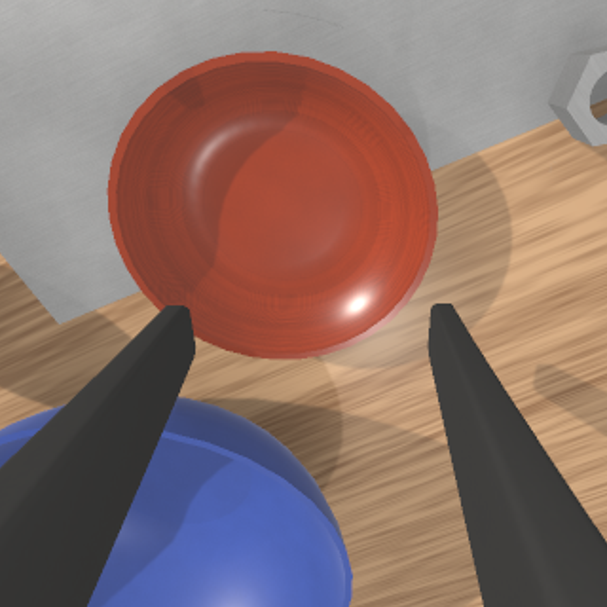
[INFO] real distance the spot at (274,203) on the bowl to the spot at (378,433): 138 millimetres
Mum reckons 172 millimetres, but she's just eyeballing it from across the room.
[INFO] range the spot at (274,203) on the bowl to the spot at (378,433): 138 millimetres
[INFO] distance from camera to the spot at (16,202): 200 millimetres
